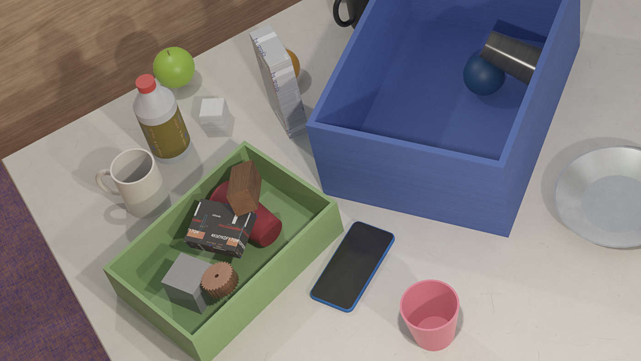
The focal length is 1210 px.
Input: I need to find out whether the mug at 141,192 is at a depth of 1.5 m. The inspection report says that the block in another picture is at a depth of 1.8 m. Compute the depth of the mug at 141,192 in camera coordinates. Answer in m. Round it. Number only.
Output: 1.9
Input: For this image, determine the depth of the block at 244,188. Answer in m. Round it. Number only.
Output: 1.8
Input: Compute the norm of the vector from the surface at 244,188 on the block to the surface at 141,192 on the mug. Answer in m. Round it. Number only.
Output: 0.2
